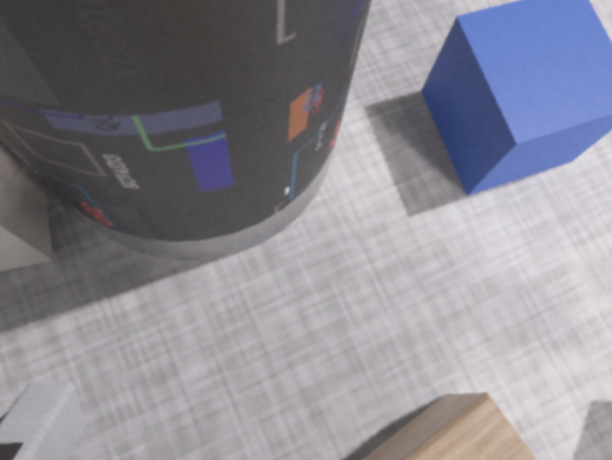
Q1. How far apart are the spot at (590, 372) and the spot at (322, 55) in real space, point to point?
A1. Approx. 9.2 cm

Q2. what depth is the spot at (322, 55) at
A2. Approx. 6.5 cm

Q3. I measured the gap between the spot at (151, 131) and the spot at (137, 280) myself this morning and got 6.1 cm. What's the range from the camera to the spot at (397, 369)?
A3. Approx. 11.6 cm

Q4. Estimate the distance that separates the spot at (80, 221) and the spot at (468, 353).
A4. Approx. 8.4 cm

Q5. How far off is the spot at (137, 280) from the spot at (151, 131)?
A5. 6.1 cm

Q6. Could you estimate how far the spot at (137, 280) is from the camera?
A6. Approx. 11.8 cm

